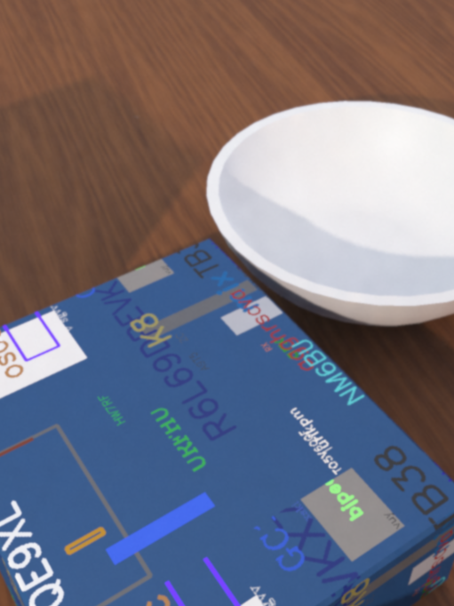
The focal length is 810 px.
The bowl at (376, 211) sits 0.241 metres from the camera.
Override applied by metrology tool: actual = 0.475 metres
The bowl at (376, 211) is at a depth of 0.475 metres.
